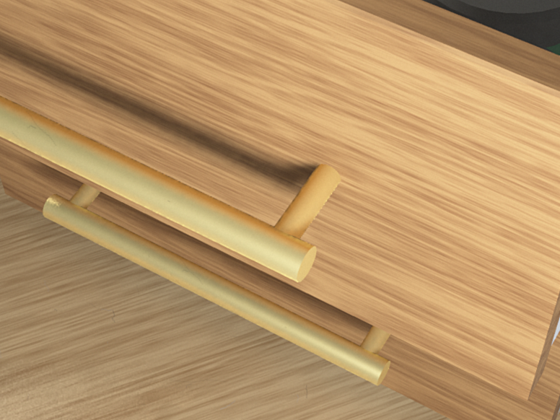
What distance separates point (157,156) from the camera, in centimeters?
43.7 centimeters
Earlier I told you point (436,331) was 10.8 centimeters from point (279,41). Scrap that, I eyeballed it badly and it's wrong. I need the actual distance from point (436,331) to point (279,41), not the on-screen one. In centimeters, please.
11.6 centimeters
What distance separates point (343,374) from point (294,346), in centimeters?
2.7 centimeters
